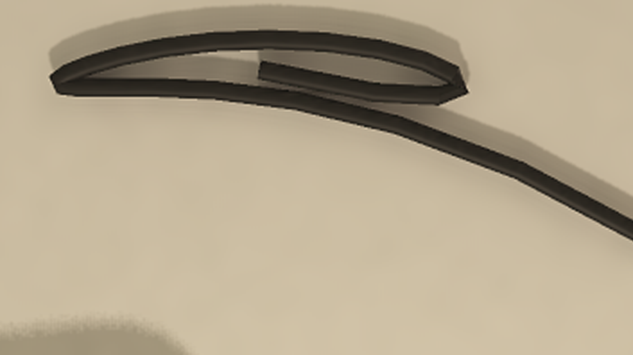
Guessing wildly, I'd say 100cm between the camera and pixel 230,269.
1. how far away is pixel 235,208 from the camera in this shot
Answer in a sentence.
Pixel 235,208 sits 36.1cm from the camera.
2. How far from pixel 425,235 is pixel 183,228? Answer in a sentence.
The segment joining pixel 183,228 and pixel 425,235 has a length of 8.8cm.
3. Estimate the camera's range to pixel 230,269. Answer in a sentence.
The z-distance from the camera to pixel 230,269 is 36.6cm.
